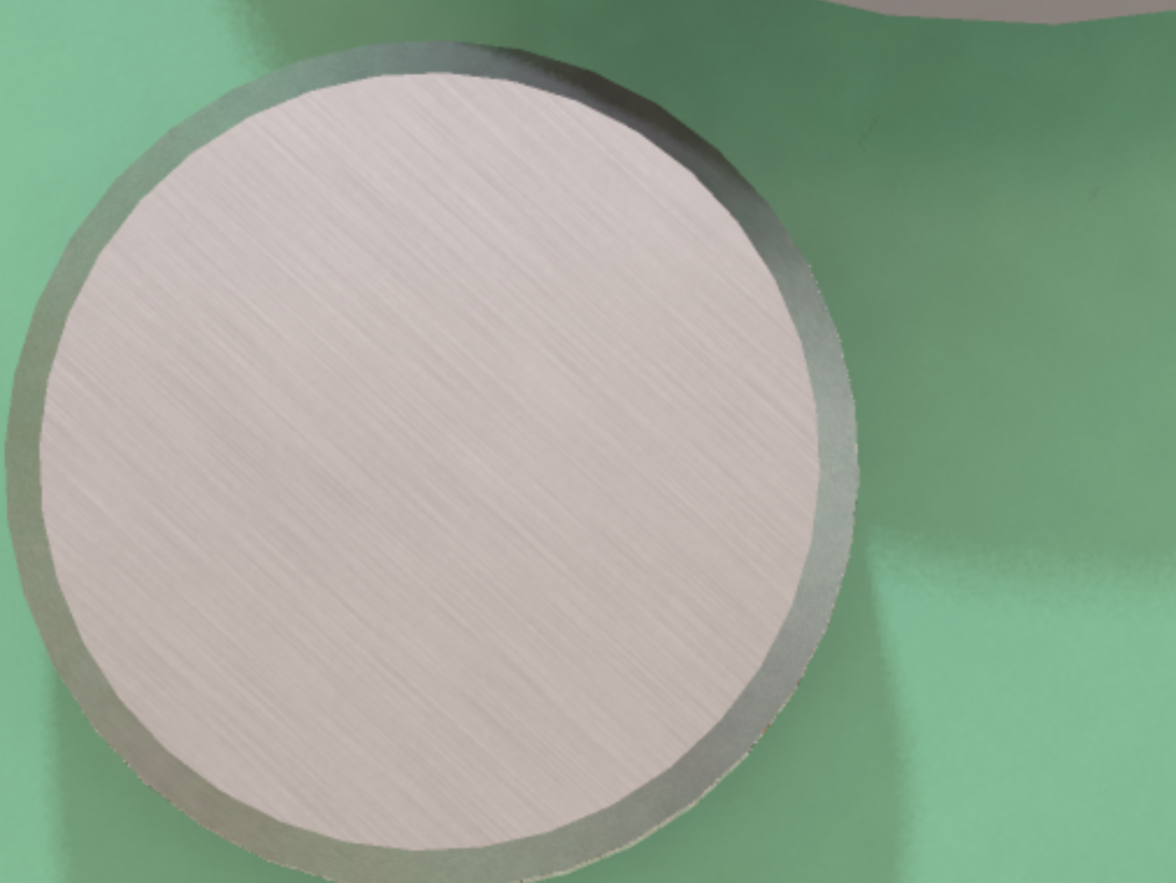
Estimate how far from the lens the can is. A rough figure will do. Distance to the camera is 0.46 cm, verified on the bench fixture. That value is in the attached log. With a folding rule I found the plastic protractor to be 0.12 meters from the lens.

That 0.46 cm doesn't fit this picture. I'd estimate 0.46 meters.

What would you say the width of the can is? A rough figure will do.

About 0.08 meters.

